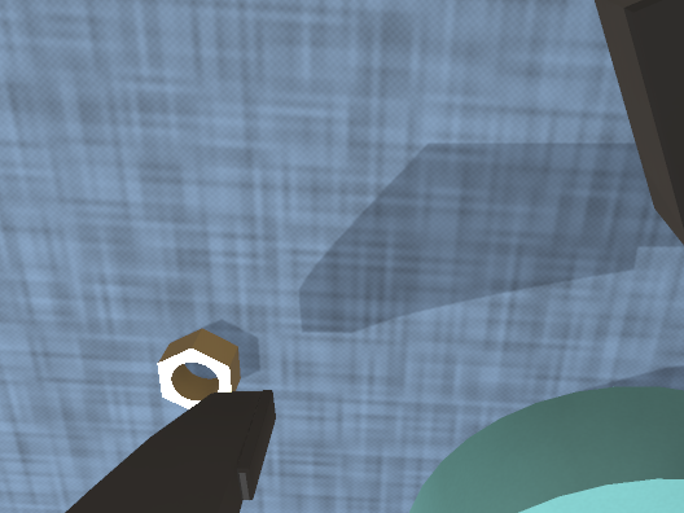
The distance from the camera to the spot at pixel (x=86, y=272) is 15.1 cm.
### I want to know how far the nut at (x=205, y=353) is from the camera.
approximately 14.8 cm

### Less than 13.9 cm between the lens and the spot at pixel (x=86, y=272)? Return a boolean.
false

